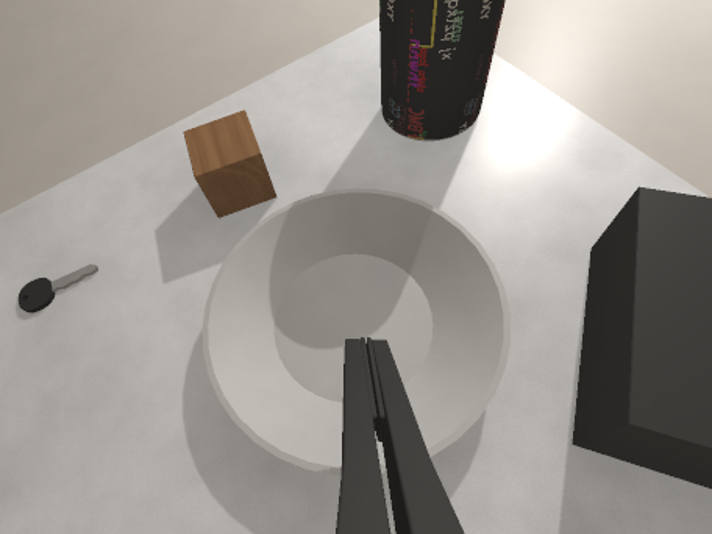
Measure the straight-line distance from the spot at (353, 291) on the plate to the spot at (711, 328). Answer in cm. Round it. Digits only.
15
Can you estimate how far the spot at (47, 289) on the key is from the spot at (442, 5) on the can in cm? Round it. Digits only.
27
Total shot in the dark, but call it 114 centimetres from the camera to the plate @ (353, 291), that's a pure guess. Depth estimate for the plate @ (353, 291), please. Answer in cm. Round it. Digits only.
24
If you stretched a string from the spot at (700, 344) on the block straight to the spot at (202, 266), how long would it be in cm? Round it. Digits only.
24
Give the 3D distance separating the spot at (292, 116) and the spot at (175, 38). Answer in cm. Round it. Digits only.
16
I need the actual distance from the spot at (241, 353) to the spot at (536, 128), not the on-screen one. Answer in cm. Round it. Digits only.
23
